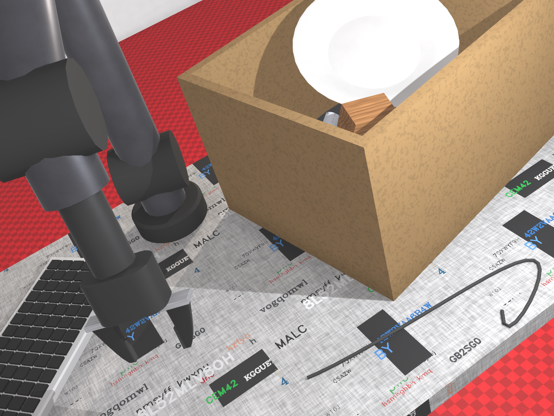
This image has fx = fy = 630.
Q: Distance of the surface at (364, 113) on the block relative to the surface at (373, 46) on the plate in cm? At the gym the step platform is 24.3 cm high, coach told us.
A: About 15.2 cm
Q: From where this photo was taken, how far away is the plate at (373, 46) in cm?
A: About 77.8 cm
